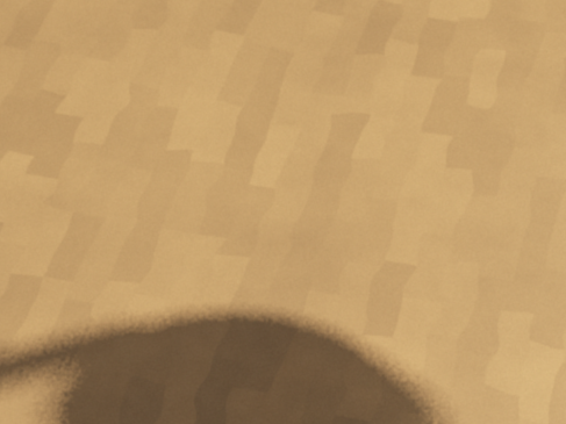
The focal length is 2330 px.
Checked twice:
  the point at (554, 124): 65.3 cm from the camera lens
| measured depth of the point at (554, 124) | 65.3 cm. |
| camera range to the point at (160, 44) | 68.2 cm. |
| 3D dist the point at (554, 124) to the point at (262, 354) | 12.4 cm. |
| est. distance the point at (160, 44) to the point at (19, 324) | 12.5 cm. |
